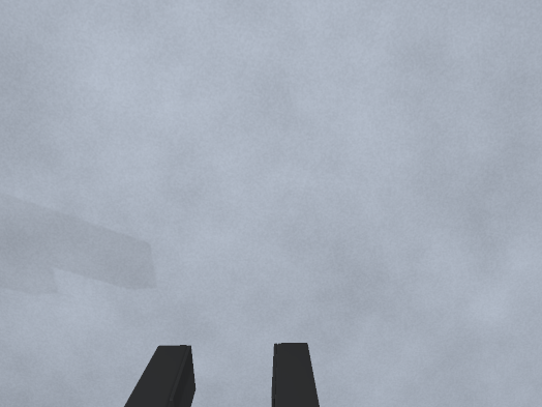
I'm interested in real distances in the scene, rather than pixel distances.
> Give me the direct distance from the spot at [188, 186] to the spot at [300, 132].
40 mm.
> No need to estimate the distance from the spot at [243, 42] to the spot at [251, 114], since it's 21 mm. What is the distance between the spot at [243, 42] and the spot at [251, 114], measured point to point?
21 mm.
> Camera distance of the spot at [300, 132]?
147 mm.
